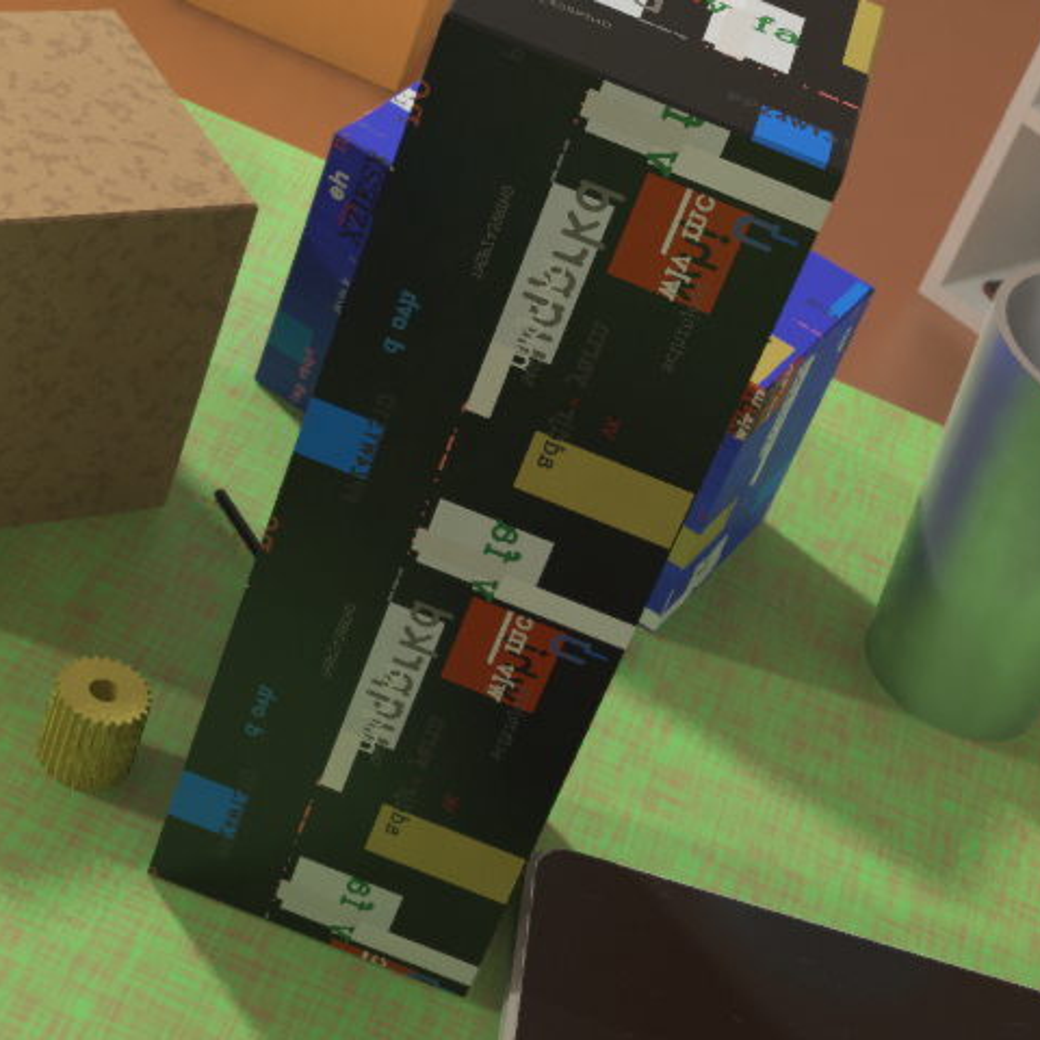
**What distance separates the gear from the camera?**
23.9 inches

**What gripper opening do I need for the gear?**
0.8 inches

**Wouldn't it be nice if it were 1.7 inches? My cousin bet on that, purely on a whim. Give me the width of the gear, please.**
0.8 inches

